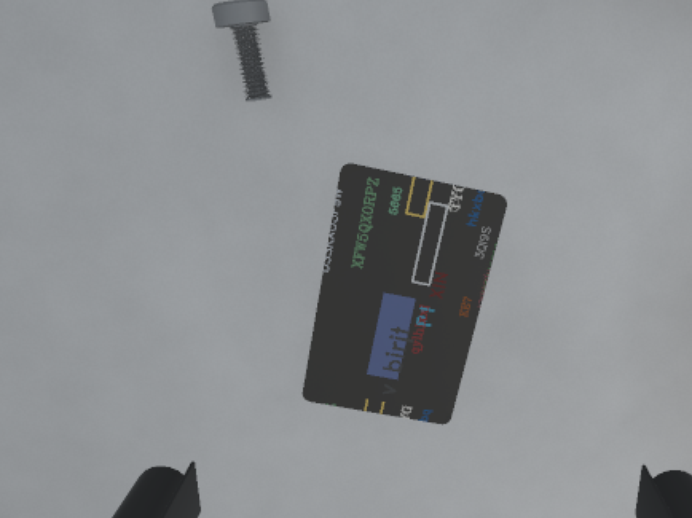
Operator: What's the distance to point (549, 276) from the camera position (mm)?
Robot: 221 mm
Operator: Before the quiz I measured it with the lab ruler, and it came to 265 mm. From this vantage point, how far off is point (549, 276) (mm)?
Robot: 265 mm
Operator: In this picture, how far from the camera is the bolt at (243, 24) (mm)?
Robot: 234 mm
